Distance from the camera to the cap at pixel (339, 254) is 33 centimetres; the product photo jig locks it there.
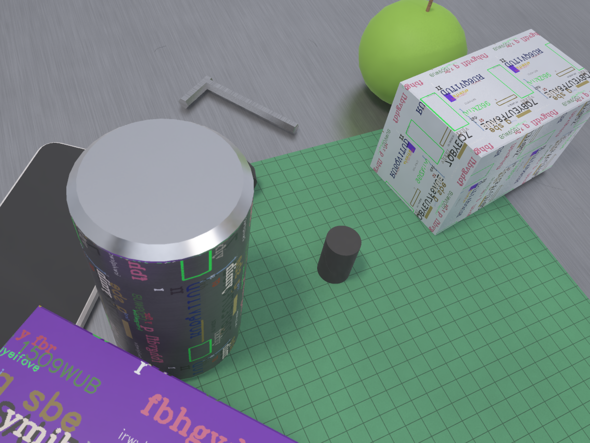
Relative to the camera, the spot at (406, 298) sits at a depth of 36 centimetres.
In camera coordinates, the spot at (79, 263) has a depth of 34 centimetres.
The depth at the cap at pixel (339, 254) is 33 centimetres.
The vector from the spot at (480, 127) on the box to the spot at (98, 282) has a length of 24 centimetres.
